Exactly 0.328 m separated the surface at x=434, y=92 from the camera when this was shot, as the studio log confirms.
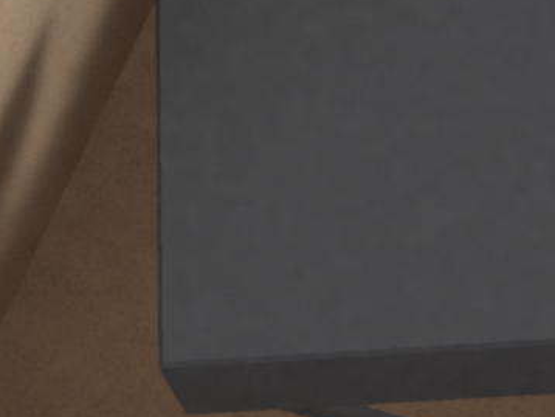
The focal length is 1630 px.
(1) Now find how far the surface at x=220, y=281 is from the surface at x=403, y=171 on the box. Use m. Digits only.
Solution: 0.042
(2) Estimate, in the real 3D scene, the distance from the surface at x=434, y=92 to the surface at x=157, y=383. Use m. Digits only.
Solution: 0.244
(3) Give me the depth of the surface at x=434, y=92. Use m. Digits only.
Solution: 0.328
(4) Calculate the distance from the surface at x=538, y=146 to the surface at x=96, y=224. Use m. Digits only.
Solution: 0.254
